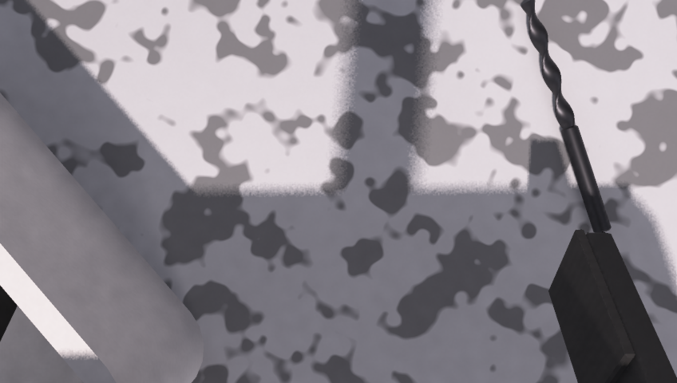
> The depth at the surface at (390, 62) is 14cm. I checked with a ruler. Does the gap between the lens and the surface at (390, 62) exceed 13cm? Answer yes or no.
Yes
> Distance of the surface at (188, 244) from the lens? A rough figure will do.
14cm
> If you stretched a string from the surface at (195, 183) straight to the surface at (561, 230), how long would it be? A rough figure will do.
9cm
